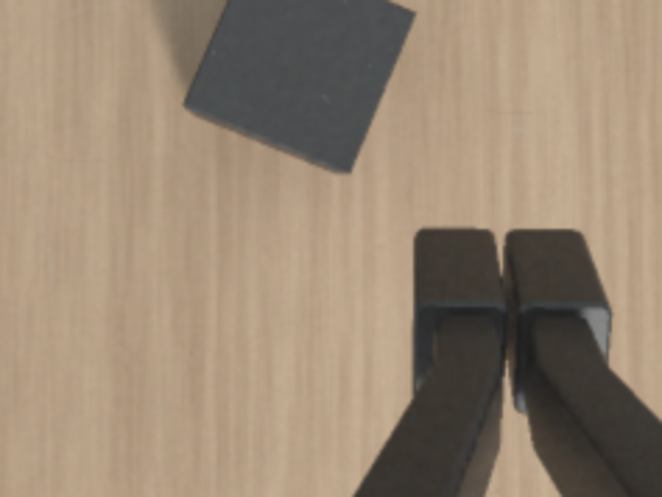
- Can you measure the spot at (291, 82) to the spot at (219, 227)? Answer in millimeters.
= 45
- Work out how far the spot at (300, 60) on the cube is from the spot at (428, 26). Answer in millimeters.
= 45
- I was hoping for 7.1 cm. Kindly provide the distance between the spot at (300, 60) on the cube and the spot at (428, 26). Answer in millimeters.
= 45
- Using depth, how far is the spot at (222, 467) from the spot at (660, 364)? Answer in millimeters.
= 98
